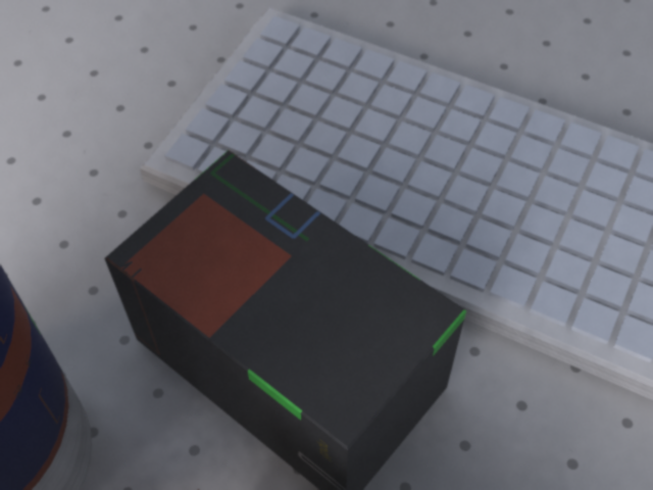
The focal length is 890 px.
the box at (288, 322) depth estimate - 0.33 meters
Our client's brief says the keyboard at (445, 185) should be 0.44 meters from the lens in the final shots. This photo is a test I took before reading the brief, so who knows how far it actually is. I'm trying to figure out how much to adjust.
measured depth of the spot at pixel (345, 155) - 0.44 meters
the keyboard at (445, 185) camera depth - 0.43 meters
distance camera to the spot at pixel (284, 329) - 0.33 meters
